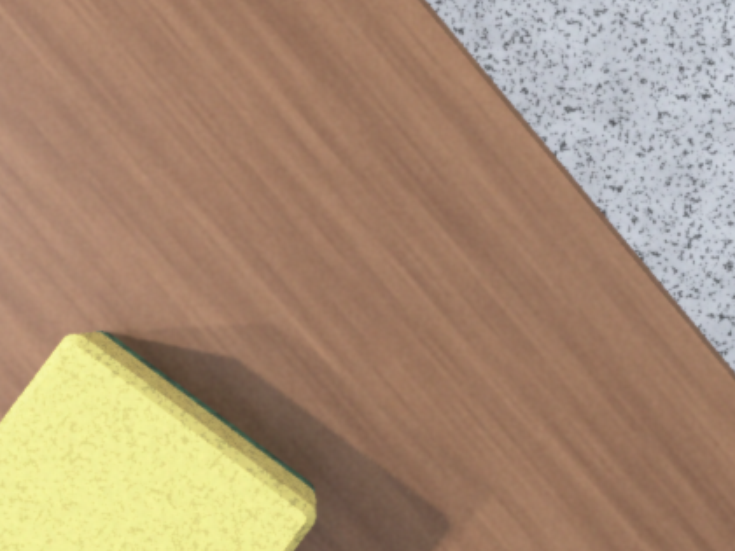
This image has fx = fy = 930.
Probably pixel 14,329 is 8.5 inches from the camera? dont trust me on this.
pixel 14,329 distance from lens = 8.4 inches
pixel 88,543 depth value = 7.3 inches
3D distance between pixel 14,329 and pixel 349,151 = 3.5 inches
